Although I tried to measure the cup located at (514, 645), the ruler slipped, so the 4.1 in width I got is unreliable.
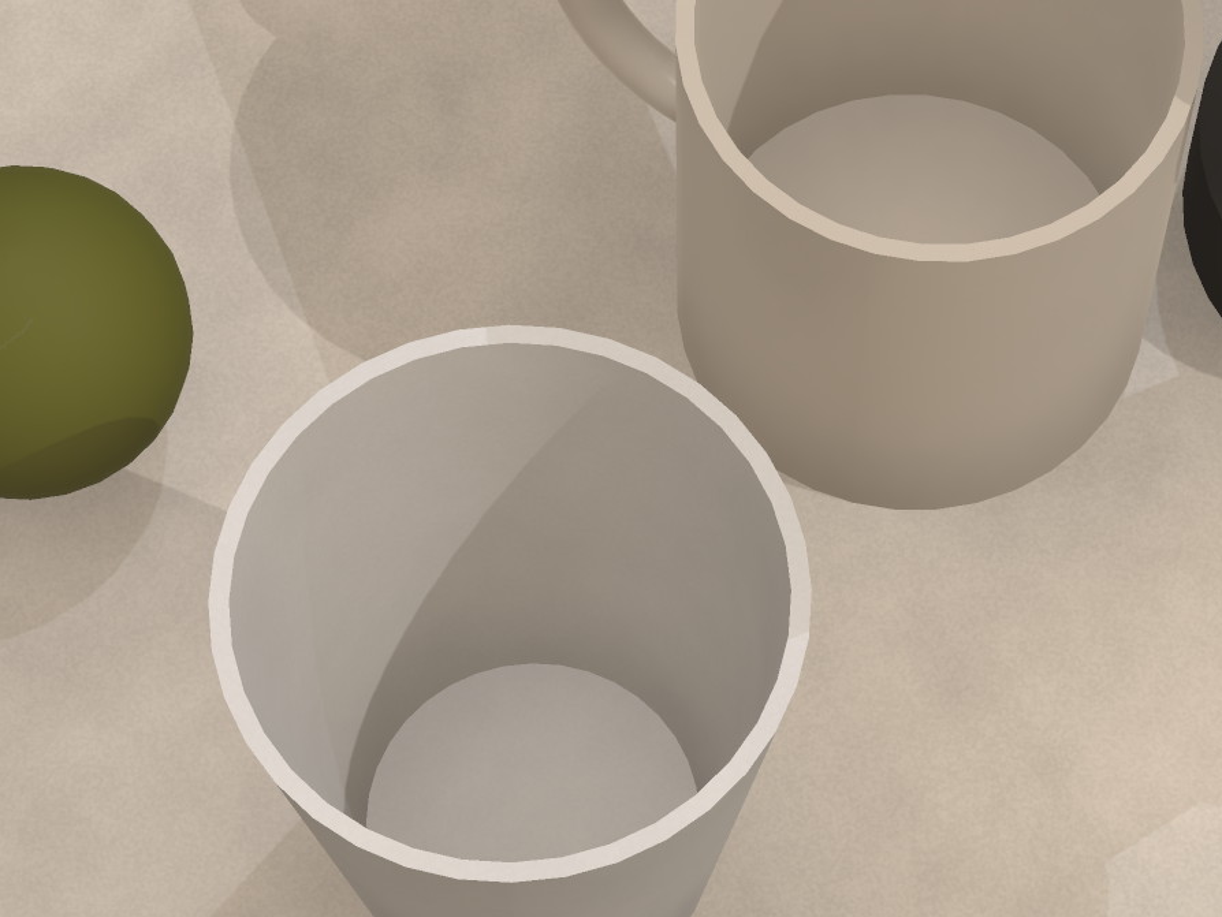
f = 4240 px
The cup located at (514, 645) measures 3.4 in across.
